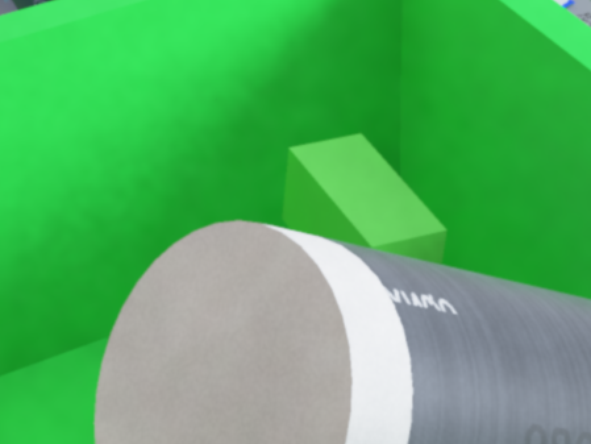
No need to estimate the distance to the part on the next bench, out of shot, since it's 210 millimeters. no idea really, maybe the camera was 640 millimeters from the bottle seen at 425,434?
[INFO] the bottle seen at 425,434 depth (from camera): 367 millimeters
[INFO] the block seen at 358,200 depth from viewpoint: 595 millimeters
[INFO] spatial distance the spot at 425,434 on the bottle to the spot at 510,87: 288 millimeters
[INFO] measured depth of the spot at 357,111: 699 millimeters
